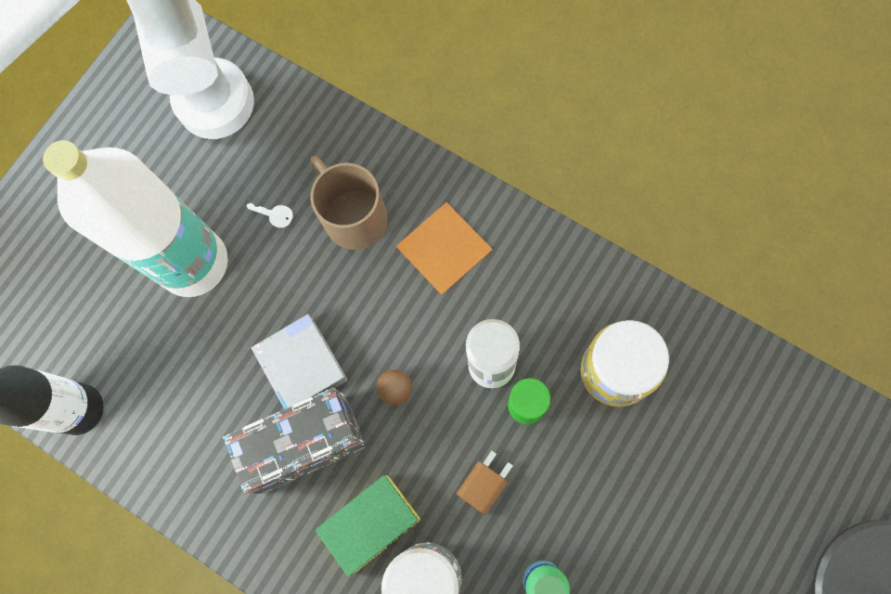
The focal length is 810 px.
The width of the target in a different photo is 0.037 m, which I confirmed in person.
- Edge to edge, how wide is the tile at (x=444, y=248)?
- roughly 0.081 m
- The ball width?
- roughly 0.038 m
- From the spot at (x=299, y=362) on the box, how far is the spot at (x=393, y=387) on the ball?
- roughly 0.115 m
